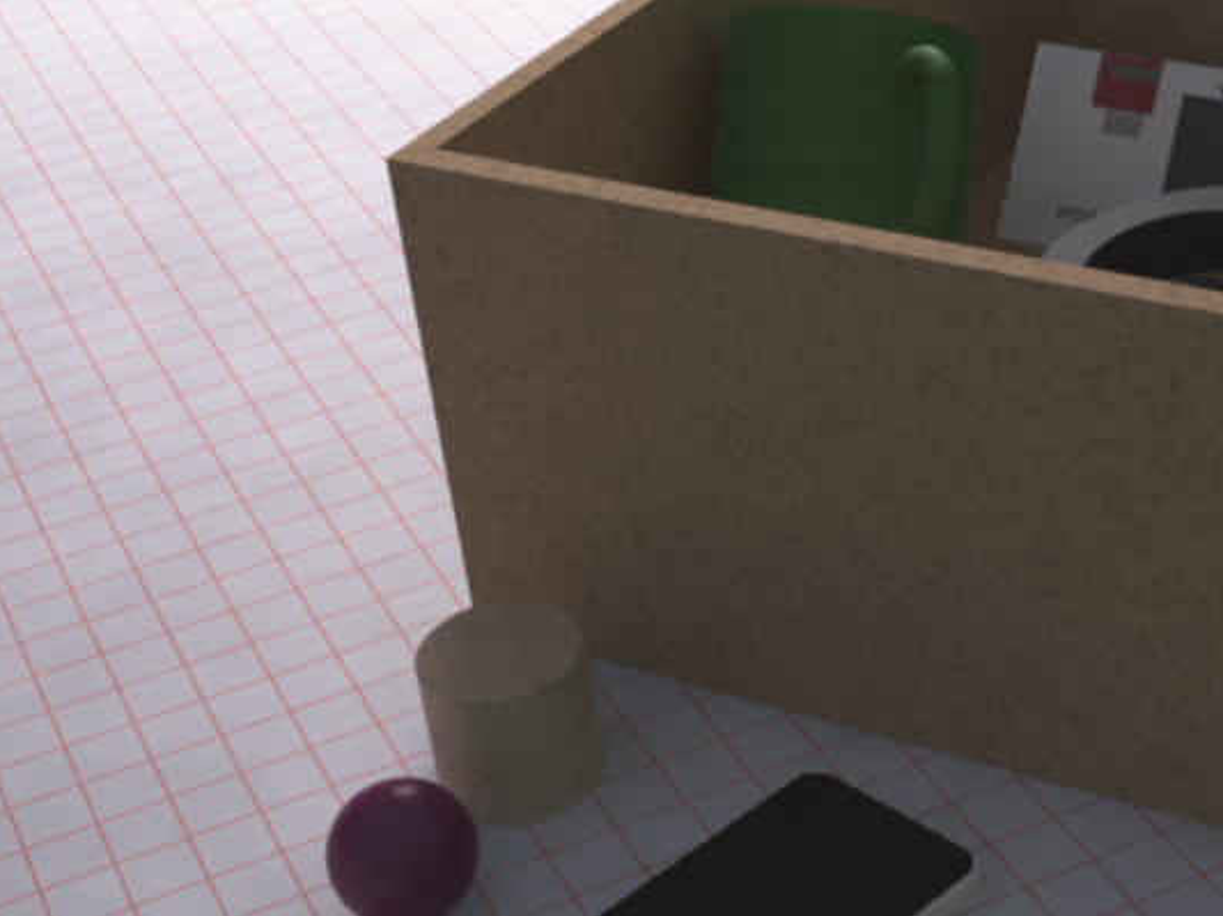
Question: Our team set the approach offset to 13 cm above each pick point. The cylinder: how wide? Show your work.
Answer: Depth ≈ 80.7 cm
Endpoints: (427, 729), (595, 695)
Span in pixels = √((595 - 427)² + (729 - 695)²) = 171 px
Focal length ≈ 2750 px
Physical span = depth × span in pixels / focal length = 80.7 × 171 / 2750 = 5.0 cm
